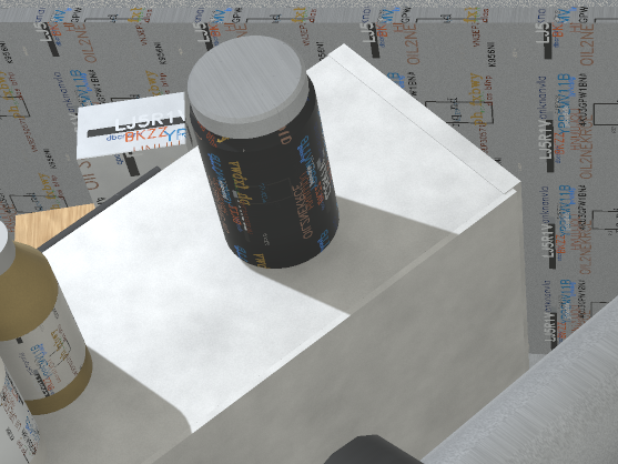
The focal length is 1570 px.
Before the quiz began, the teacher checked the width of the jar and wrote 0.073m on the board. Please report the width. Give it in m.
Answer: 0.073m
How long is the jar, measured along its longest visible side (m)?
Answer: 0.149m
